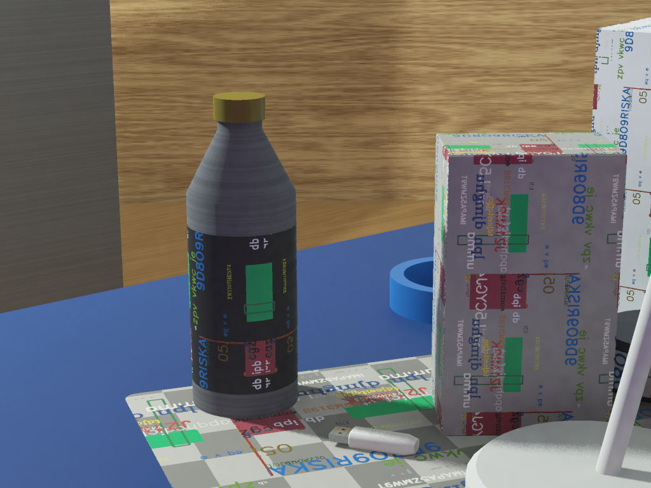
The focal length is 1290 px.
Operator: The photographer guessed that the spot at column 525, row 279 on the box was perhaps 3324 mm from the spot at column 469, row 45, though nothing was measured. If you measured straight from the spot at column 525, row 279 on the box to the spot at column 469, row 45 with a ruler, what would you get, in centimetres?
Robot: 348.5
